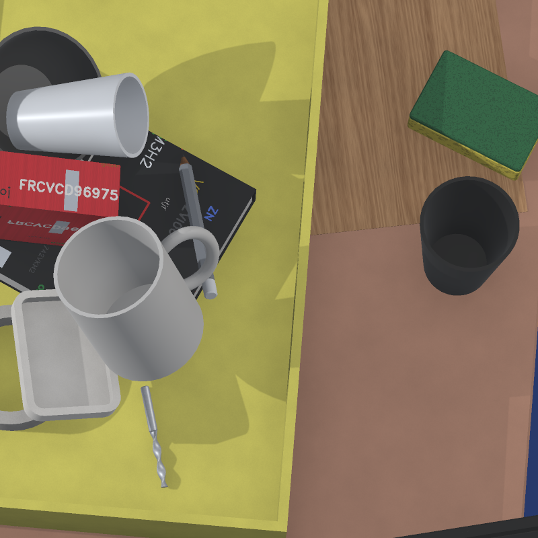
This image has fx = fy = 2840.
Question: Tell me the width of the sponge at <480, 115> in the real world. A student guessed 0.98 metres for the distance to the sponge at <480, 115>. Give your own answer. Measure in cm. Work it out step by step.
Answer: Depth: about 227.4 cm
Endpoints: (460, 154), (499, 76)
Size in the image = sqrt((499 - 460)^2 + (154 - 76)^2) = 87 px
Real size = depth * size in the image / focal length = 227.4 * 87 / 2840 = 7.0 cm
